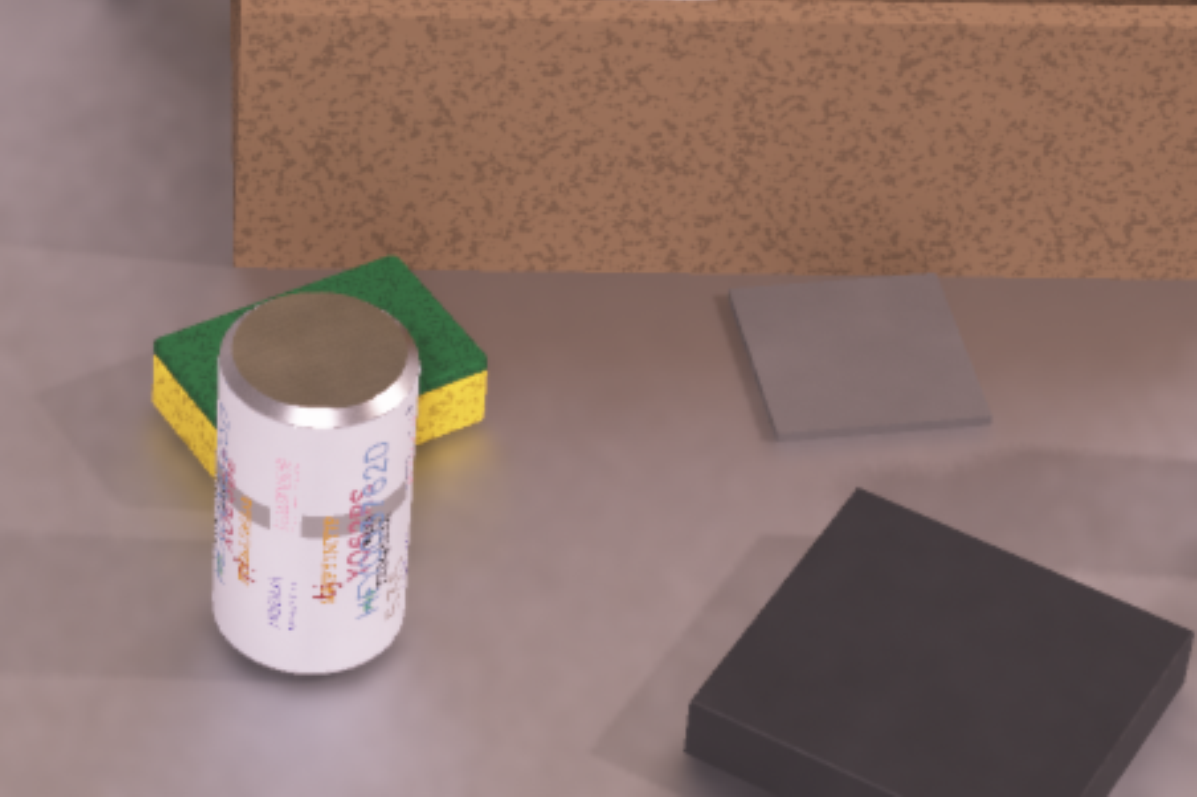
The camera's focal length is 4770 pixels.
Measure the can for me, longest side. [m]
The longest visible dimension of the can is 0.13 m.
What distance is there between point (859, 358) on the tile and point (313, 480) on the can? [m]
The distance from point (859, 358) on the tile to point (313, 480) on the can is 0.28 m.
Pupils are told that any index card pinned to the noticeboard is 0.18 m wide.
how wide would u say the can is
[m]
Edge to edge, the can spans 0.07 m.
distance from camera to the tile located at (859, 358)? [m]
The range from the camera to the tile located at (859, 358) is 1.74 m.
